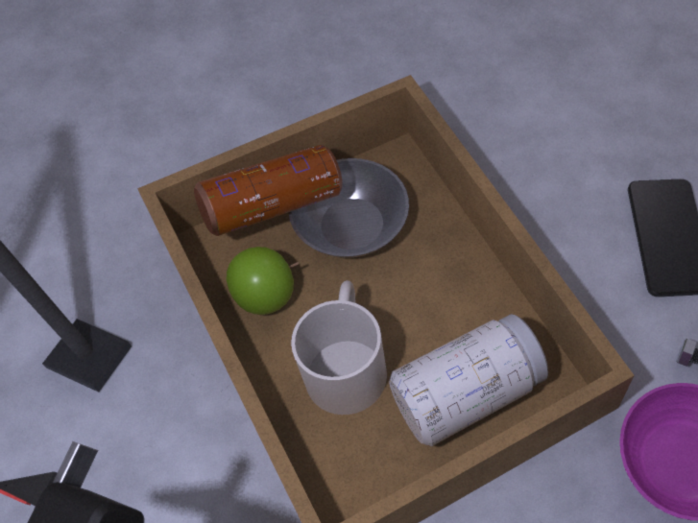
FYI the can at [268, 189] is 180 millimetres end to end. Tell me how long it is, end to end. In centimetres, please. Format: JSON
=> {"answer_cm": 18}
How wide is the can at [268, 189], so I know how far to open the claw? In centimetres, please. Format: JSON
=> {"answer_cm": 6.7}
